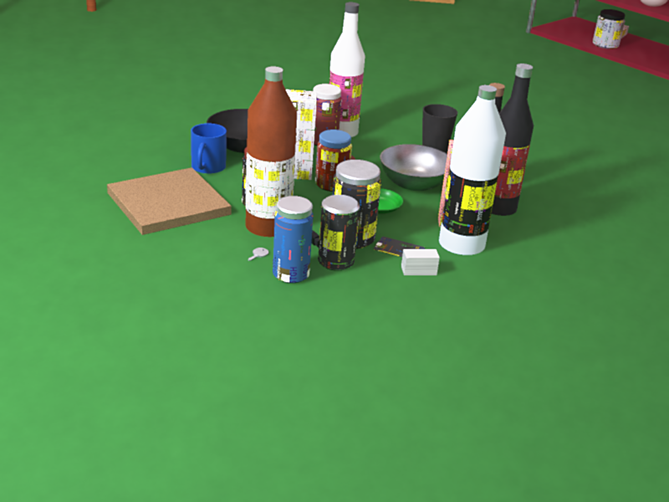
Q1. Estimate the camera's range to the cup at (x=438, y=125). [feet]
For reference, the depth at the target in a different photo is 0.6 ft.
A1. 6.4 ft.

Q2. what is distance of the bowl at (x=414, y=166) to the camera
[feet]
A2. 6.4 ft.

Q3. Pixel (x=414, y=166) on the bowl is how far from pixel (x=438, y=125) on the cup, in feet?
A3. 0.3 ft.

